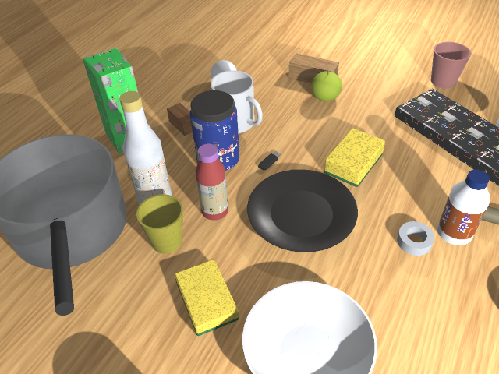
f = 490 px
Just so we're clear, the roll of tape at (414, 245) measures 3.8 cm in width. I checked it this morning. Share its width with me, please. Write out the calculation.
Real span = 3.8 cm (given)
So the width is 3.8 cm.
